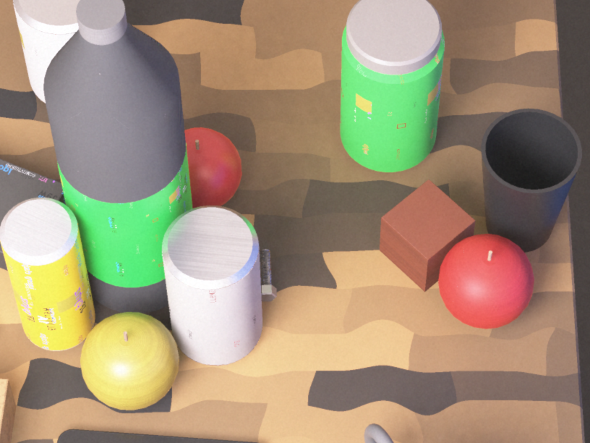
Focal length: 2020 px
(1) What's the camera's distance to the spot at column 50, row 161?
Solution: Approximately 156 cm.
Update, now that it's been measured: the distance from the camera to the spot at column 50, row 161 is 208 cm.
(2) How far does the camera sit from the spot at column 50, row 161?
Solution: 208 cm.
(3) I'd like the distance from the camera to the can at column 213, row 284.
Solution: Approximately 182 cm.
